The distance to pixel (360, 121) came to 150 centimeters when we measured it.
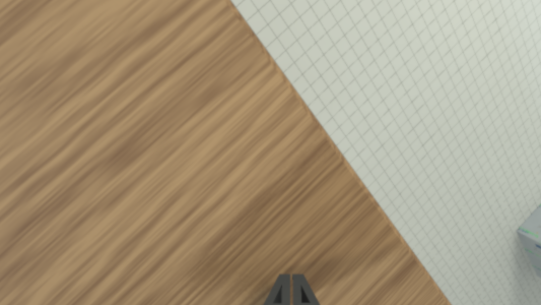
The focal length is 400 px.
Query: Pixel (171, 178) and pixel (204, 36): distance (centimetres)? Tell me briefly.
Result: Straight line: 5.3 centimeters.
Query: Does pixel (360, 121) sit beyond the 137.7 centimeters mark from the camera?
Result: Yes.
